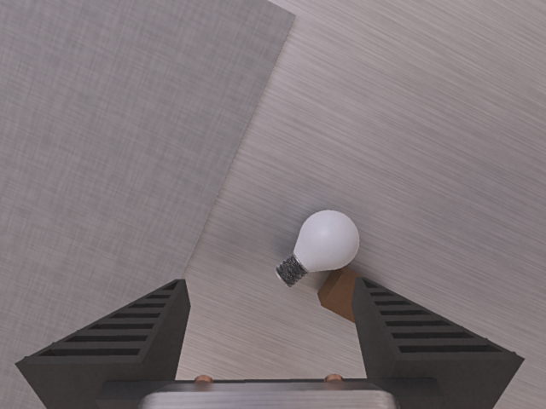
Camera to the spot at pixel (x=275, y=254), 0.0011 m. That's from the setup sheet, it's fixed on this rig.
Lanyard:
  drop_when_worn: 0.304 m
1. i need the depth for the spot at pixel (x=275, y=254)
Roughly 0.174 m. The 0.0011 m figure must have the wrong number or unit.
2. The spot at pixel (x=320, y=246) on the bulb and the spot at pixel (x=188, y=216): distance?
approximately 0.074 m
